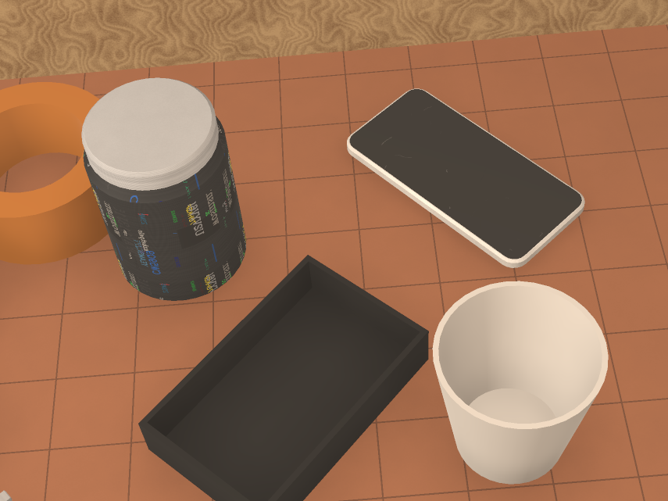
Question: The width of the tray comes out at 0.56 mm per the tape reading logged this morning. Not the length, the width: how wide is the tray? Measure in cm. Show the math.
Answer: 0.56 mm can't be right, so I'll go by the picture.
Depth ~ 66.6 cm
Edges: (226, 335), (351, 445)
Apparent size = sqrt((351 - 226)**2 + (445 - 335)**2) = 167 px
Focal length ~ 1170 px
True size = depth * apparent size / focal length = 66.6 * 167 / 1170 = 9.5 cm
